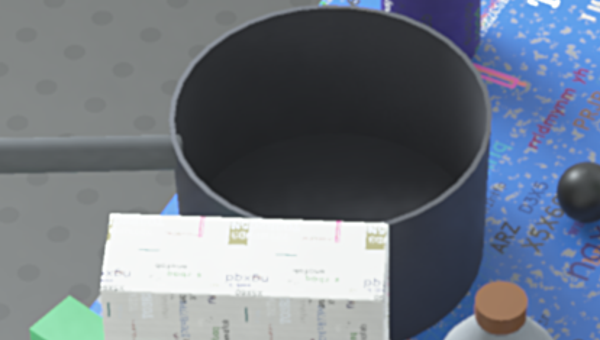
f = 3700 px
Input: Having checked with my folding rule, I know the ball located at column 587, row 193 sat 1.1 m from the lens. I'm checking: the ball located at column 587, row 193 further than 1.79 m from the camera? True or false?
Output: False.
